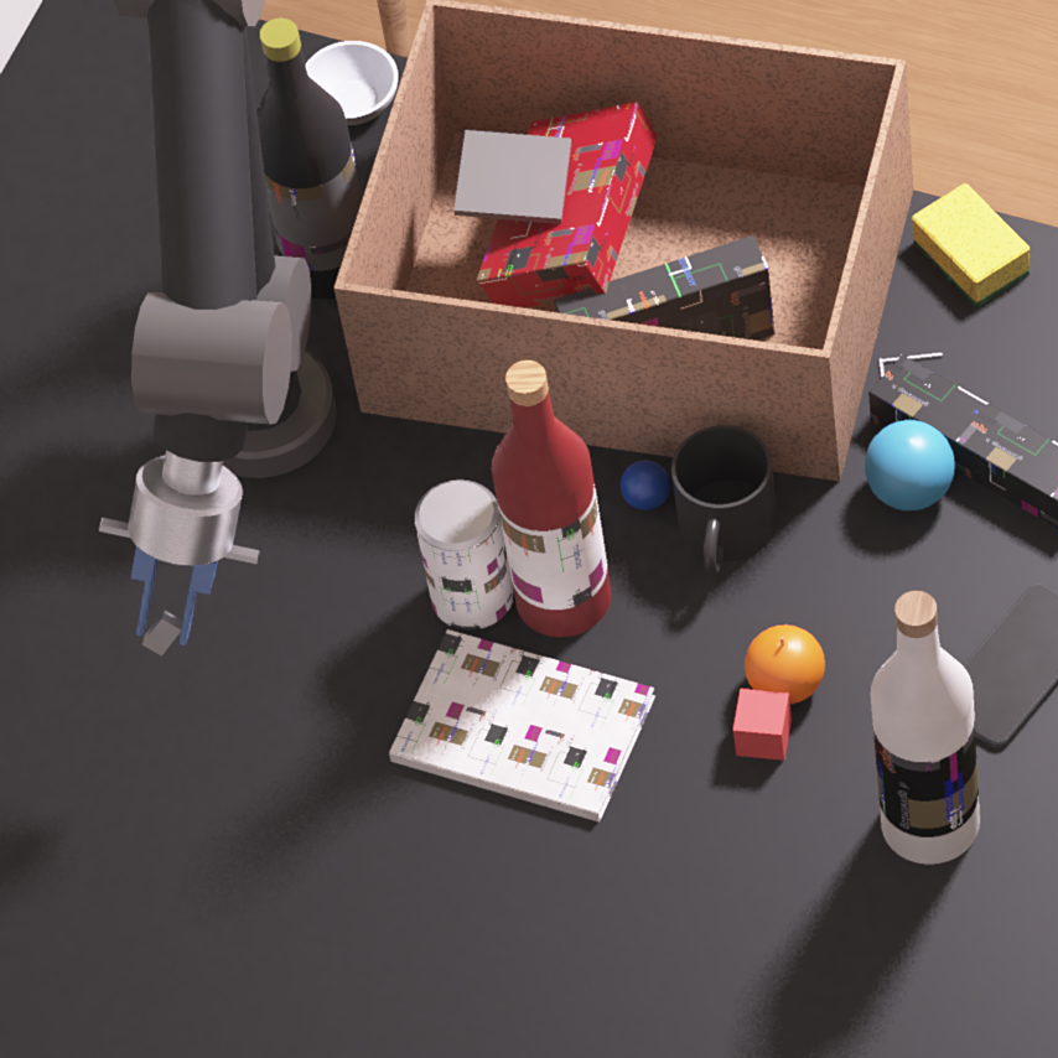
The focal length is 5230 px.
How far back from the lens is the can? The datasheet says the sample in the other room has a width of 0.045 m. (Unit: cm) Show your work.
True size ≈ 6.4 cm
Opposite edges: (424, 563), (504, 547)
Size in the image = √((504 - 424)² + (563 - 547)²) = 82 px
Depth = focal length × true size / size in the image = 5230 × 6.4 / 82 = 408.2 cm
